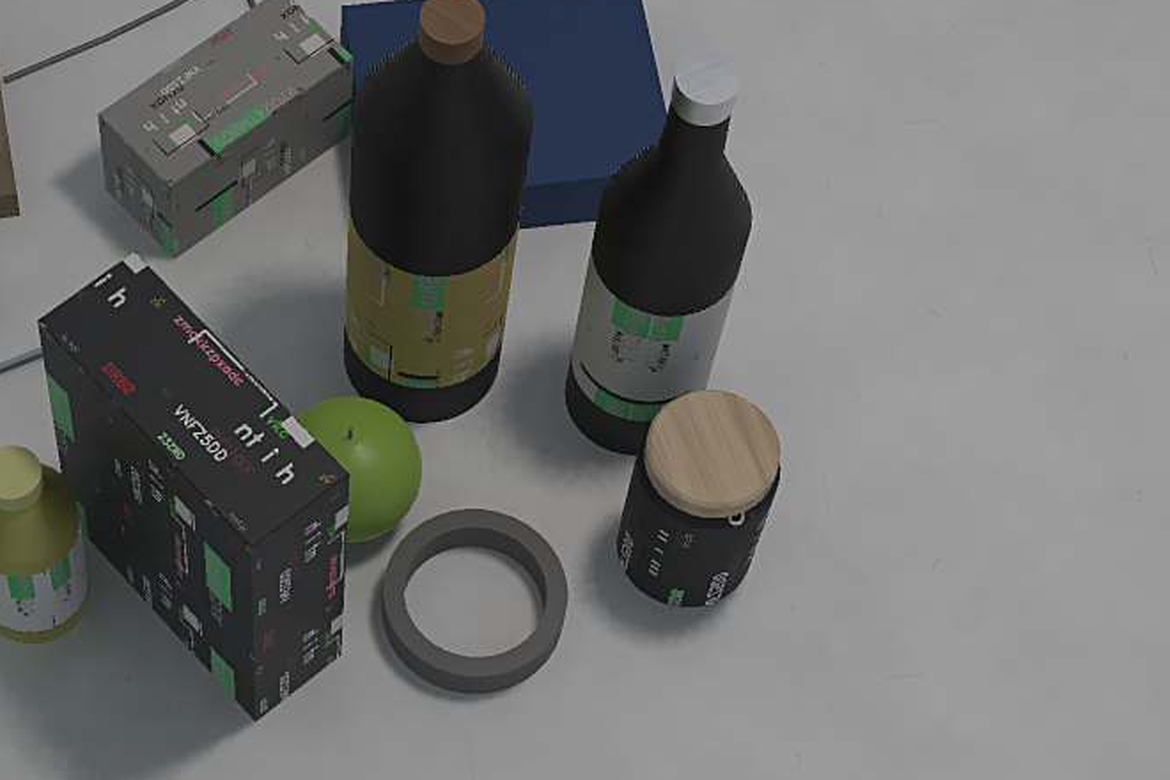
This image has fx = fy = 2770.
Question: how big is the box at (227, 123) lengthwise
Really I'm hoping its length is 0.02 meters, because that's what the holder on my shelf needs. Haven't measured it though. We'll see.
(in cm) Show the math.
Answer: Distance from the camera ≈ 156.1 cm
Edges: (118, 199), (337, 43)
Span in pixels = sqrt((337 - 118)^2 + (199 - 43)^2) = 269 px
True span = distance from the camera * span in pixels / focal length = 156.1 * 269 / 2770 = 15.2 cm
